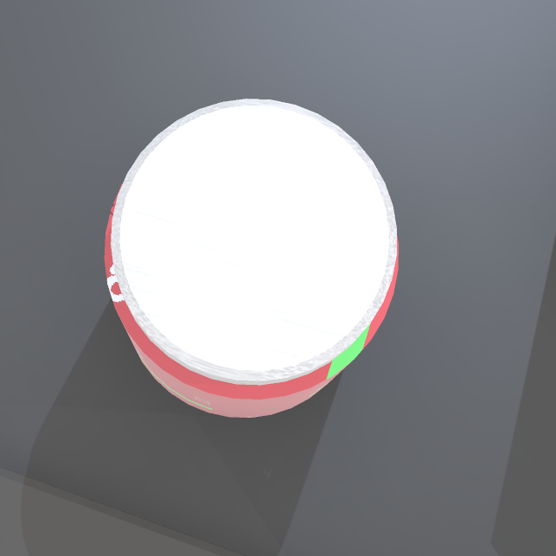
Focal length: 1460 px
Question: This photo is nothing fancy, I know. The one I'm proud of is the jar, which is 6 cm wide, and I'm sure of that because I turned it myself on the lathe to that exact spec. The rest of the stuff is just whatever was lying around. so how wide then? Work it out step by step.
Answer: True span ~ 6.0 cm (as stated)
Answer: 6.0 cm
